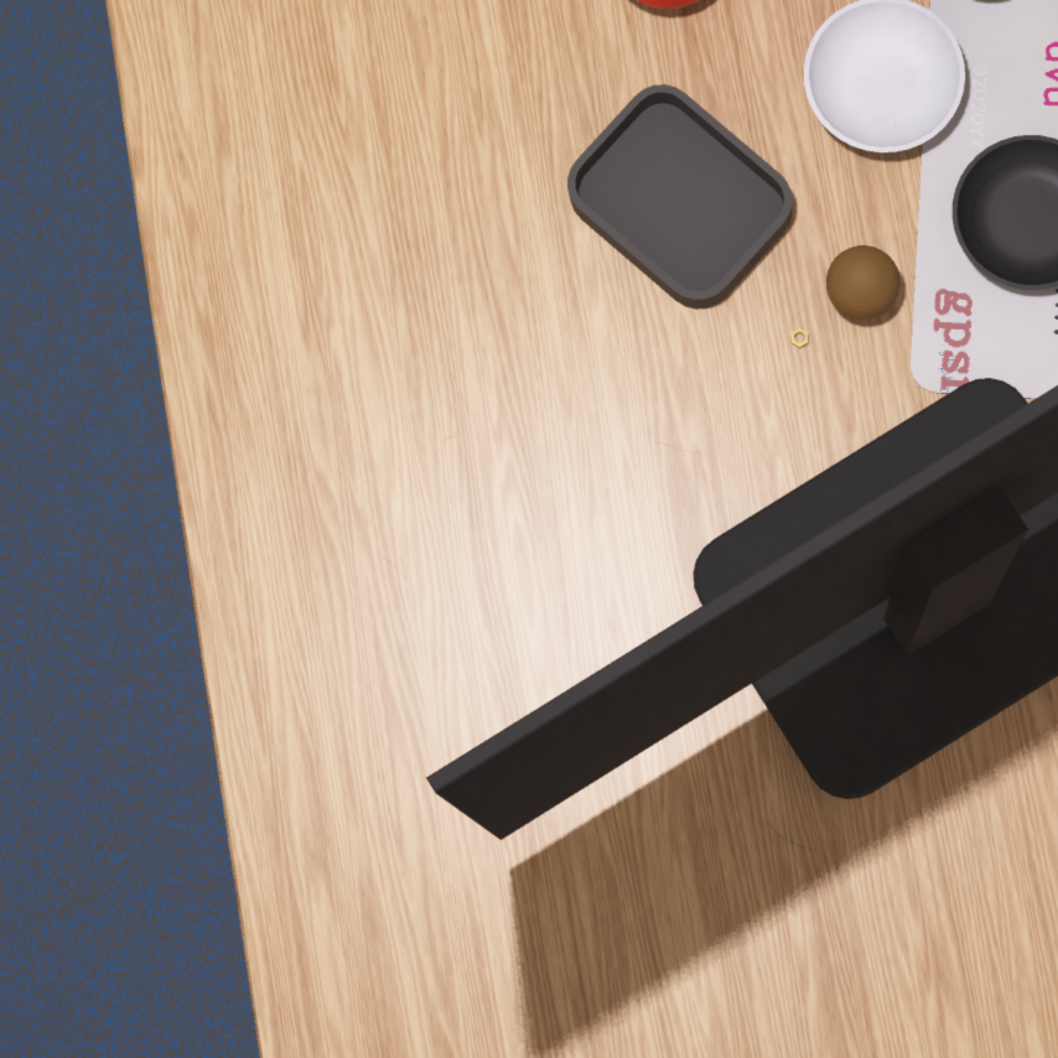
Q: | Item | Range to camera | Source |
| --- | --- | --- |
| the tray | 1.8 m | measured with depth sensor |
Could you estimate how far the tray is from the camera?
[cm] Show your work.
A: Depth ≈ 180.0 cm (as stated)
So the depth is 180.0 cm.
